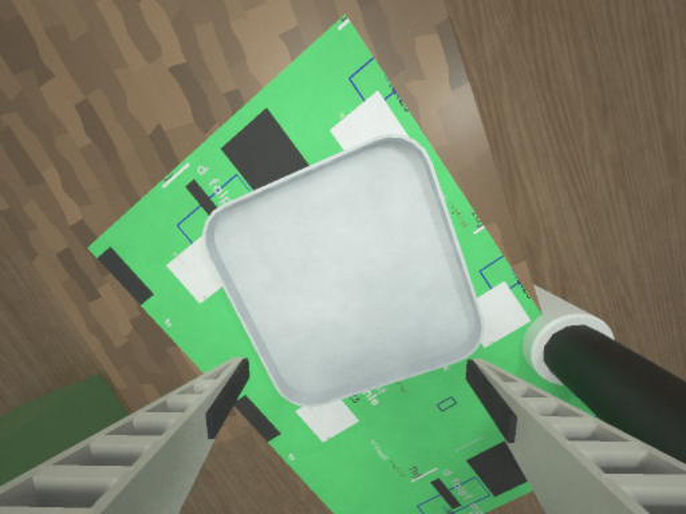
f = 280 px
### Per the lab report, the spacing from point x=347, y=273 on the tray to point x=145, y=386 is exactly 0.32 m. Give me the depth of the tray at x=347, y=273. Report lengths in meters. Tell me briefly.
0.327 m.

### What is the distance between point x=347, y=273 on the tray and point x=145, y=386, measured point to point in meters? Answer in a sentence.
I get 0.32 m.

